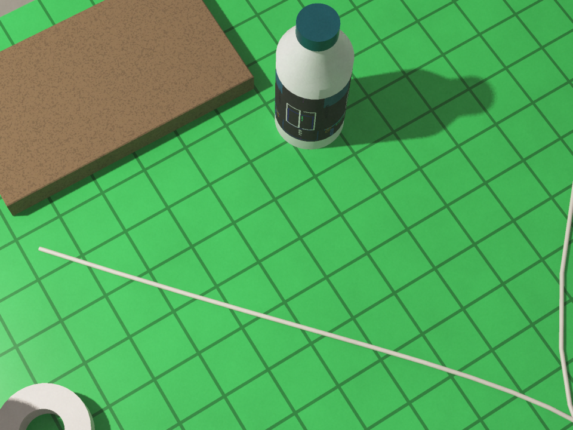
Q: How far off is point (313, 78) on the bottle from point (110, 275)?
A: about 8.5 inches
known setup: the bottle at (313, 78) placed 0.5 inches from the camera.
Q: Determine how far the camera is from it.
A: That 0.5 inches doesn't fit this picture. I'd estimate 28.3 inches.
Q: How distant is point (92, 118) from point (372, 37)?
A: about 9.5 inches
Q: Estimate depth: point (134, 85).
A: about 32 inches
